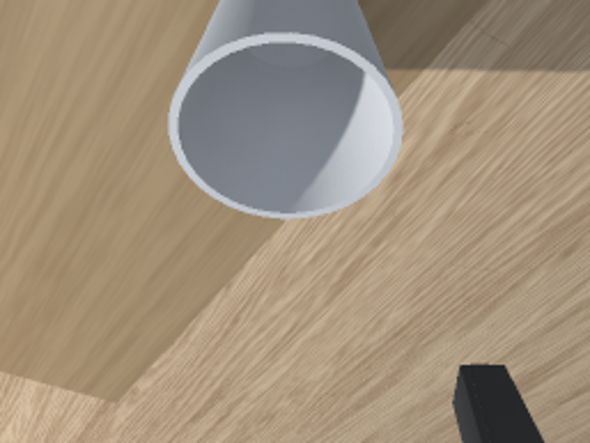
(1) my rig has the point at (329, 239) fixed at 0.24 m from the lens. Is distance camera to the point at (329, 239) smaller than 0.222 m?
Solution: no
